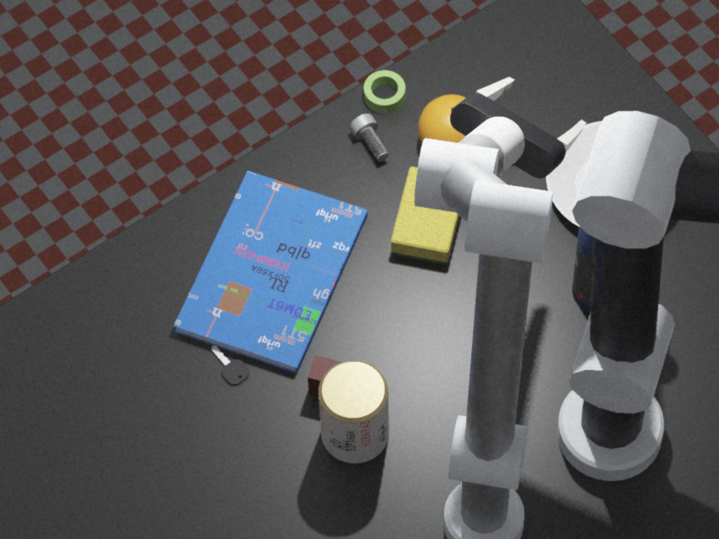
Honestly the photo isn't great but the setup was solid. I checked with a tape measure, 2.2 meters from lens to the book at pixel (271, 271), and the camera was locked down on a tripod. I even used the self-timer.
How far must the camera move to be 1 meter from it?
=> 1.2 meters.
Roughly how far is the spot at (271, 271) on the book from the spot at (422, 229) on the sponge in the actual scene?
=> 0.13 meters.
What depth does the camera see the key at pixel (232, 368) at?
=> 2.17 meters.
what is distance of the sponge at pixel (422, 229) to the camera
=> 2.2 meters.
